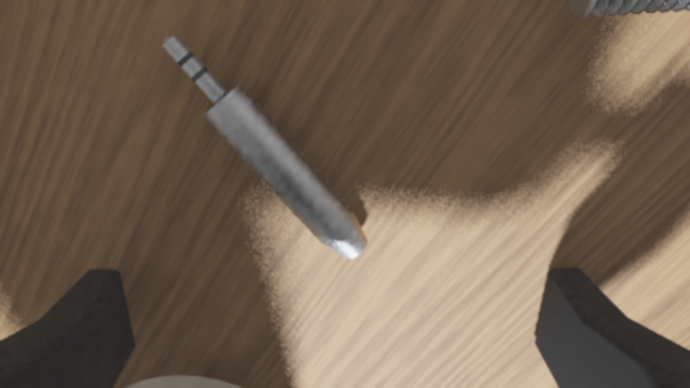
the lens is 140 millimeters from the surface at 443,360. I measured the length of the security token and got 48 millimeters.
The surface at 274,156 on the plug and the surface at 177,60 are 27 millimeters apart.
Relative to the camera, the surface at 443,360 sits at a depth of 140 millimeters.
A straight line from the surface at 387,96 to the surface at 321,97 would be 14 millimeters long.
